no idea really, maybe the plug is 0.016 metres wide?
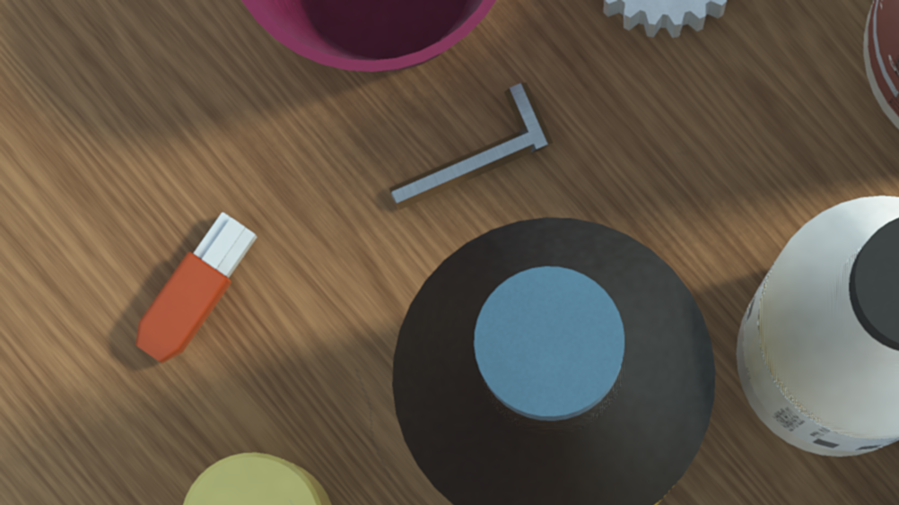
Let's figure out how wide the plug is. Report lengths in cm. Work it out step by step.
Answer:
Distance from the camera ≈ 93.3 cm
Edge pixels: (172, 273), (216, 304)
Size in the image = √((216 - 172)² + (304 - 273)²) = 54 px
Focal length ≈ 3220 px
Actual size = distance from the camera · size in the image / focal length = 93.3 · 54 / 3220 = 1.6 cm
